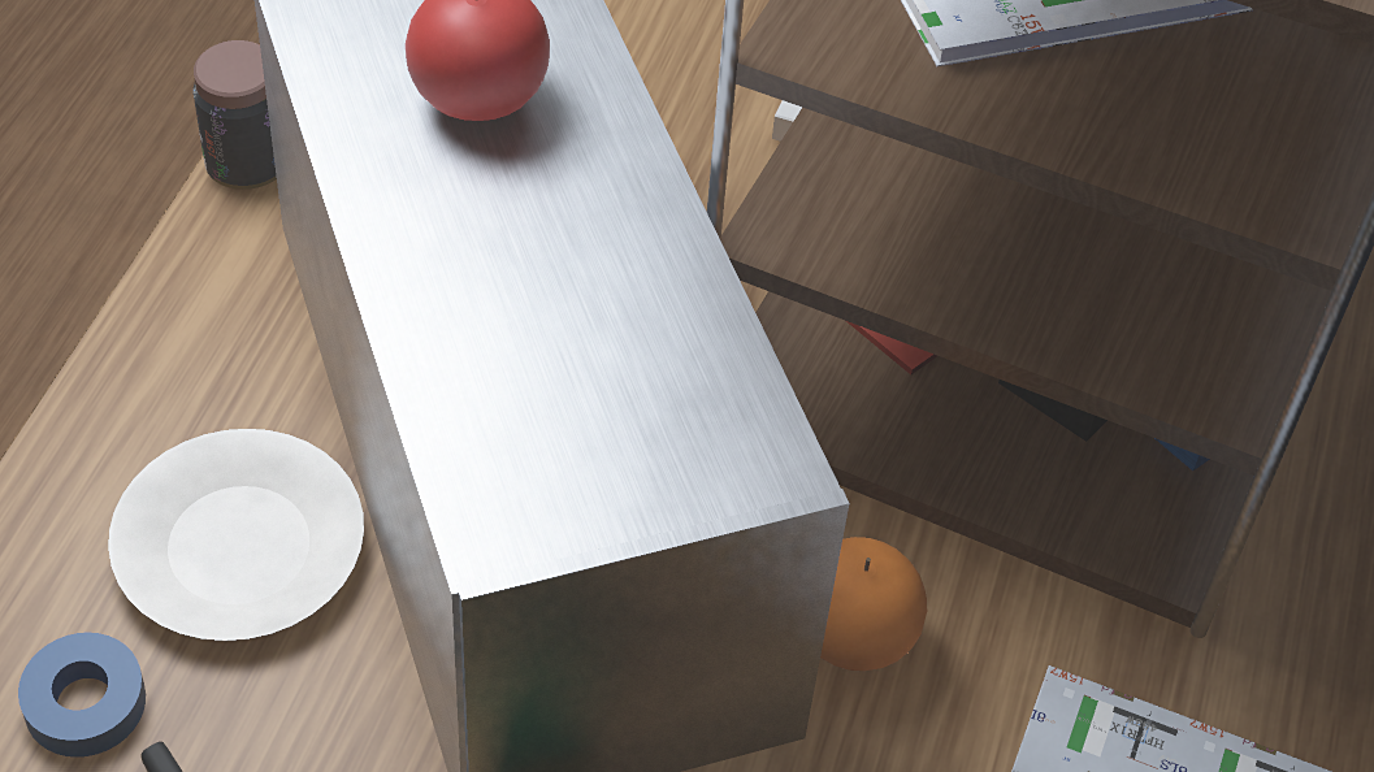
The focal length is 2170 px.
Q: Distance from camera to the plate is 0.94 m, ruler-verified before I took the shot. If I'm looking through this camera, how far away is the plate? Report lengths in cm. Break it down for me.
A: Distance from the camera ≈ 94.0 cm (given)
No estimate is needed, so the answer is 94.0 cm.
